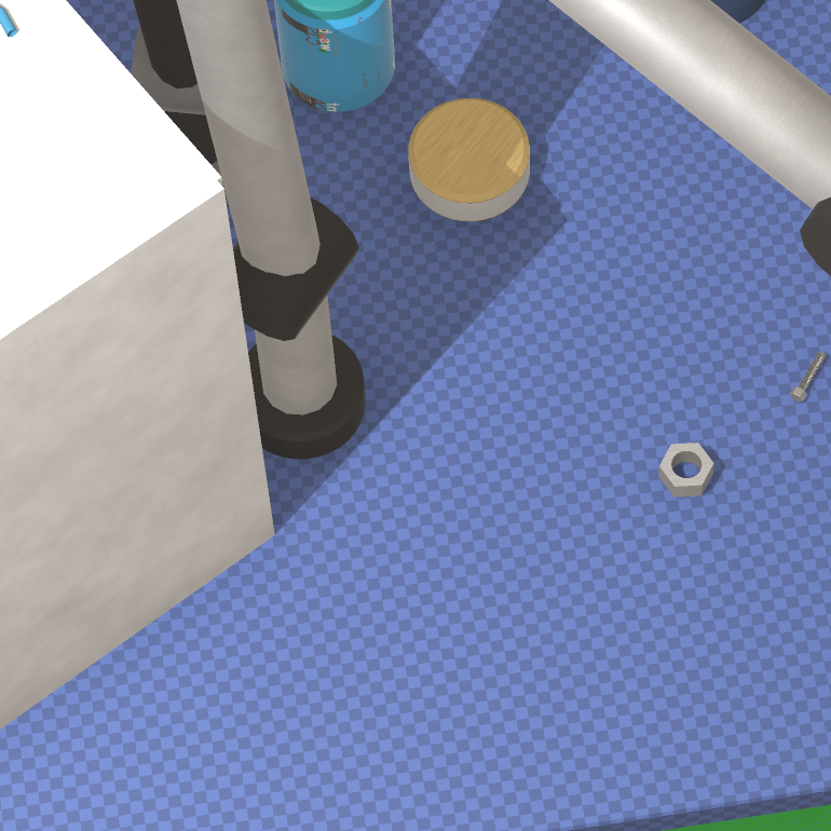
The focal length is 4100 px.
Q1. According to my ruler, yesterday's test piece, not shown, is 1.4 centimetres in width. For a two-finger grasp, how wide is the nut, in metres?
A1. 0.04

